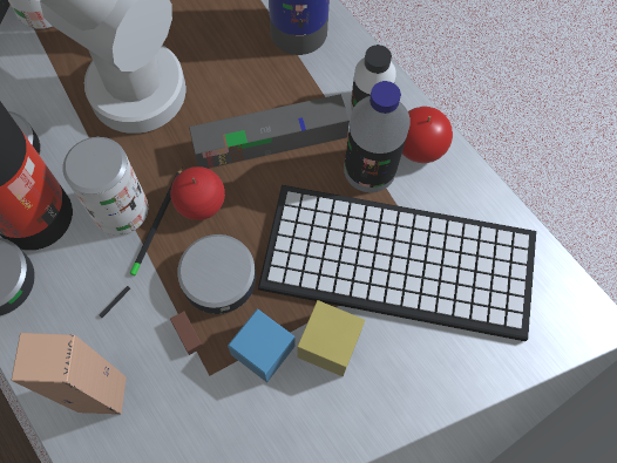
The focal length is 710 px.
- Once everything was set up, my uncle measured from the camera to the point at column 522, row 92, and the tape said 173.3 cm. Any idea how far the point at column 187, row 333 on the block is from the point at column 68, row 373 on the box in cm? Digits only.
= 17.5
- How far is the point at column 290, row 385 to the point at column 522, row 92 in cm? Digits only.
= 129.1
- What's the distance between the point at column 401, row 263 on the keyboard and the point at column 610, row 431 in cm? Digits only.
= 32.7
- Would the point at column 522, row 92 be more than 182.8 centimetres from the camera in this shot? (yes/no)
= No.
